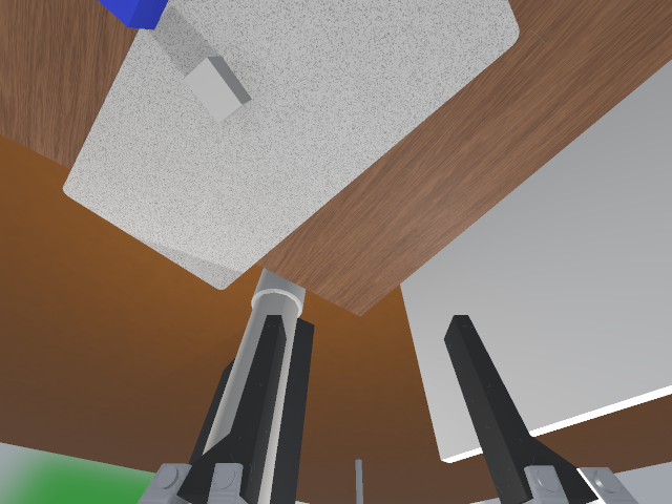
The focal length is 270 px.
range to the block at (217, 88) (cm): 26
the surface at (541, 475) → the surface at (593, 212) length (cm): 50
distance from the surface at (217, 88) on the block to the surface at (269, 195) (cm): 14
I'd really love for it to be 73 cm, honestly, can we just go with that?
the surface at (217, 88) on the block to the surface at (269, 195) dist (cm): 14
